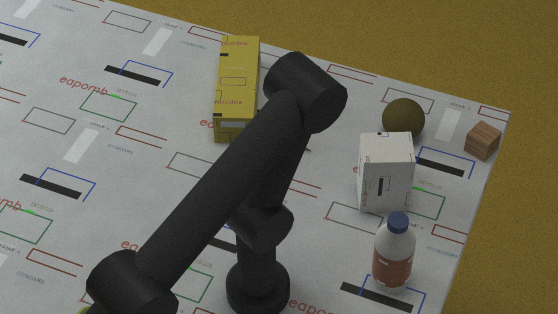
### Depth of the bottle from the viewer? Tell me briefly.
1.36m, roughly.

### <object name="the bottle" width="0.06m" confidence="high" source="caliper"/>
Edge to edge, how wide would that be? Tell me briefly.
According to the information above, 0.06m.

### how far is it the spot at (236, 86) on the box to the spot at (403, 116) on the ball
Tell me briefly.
0.3m

